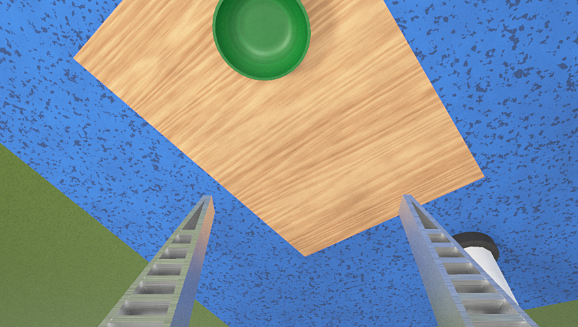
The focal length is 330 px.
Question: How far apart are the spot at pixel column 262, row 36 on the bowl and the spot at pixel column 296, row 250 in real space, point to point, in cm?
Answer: 35.9 cm

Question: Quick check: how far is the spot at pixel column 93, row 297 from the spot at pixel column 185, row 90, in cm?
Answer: 230.4 cm

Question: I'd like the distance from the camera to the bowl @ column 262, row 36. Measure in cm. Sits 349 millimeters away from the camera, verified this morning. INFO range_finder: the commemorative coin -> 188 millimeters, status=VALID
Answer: 34.9 cm

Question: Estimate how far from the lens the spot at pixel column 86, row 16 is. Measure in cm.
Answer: 35 cm

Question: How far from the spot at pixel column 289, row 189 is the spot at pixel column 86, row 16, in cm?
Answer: 31.7 cm

